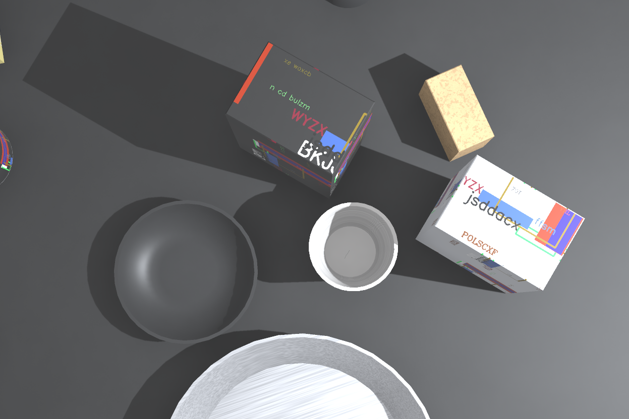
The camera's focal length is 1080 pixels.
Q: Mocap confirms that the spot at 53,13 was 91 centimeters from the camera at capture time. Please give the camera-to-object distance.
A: 91 centimeters.
